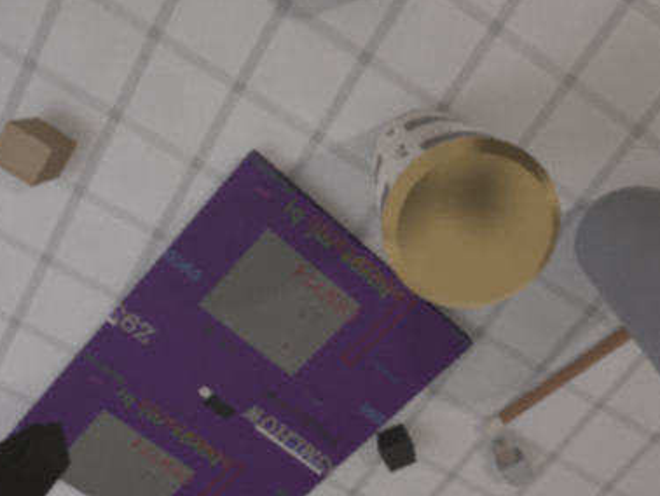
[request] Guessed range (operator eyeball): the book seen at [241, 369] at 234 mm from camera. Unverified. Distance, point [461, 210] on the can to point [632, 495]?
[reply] 314 mm
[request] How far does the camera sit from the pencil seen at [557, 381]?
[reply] 298 mm
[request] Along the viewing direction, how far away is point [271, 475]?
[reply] 330 mm
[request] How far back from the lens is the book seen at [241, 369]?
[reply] 305 mm
